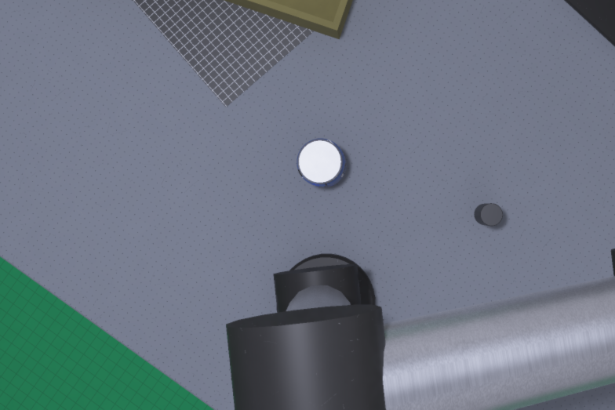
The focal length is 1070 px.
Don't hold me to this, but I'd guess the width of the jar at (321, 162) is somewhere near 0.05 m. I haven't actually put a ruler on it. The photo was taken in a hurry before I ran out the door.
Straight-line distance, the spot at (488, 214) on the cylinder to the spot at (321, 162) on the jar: 0.23 m.
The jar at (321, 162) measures 0.06 m across.
